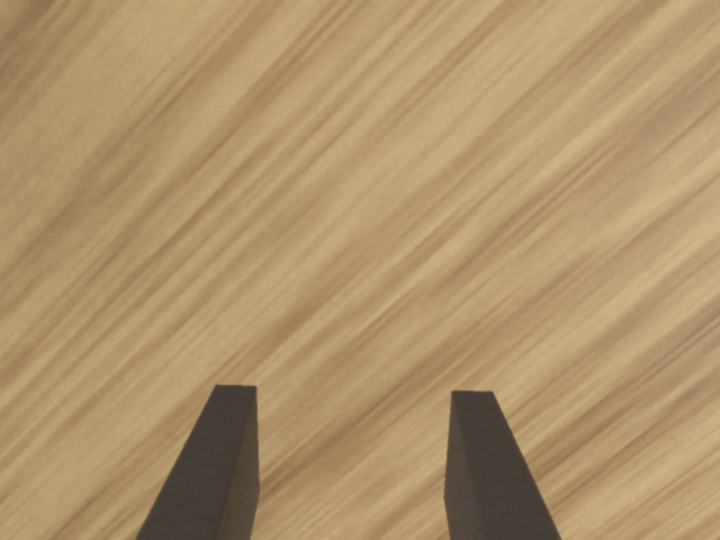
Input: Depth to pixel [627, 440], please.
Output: about 15.9 centimetres
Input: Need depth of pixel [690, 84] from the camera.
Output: about 13.2 centimetres
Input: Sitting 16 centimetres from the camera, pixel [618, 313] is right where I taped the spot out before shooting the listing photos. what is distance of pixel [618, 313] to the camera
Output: 16 centimetres
